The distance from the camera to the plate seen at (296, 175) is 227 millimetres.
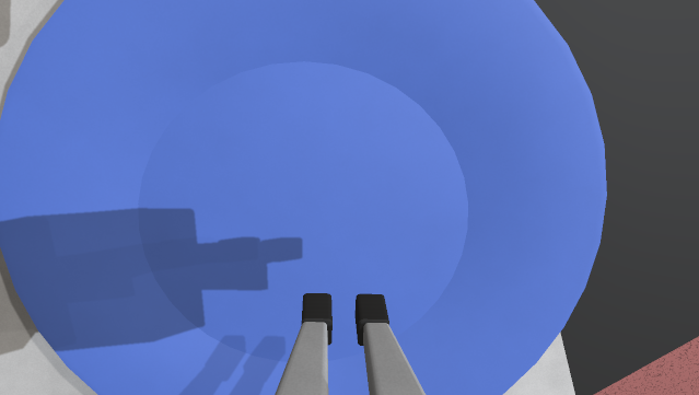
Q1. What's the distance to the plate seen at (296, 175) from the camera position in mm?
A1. The depth is 227 millimetres.

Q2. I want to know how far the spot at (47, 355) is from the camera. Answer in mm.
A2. That's 257 millimetres.

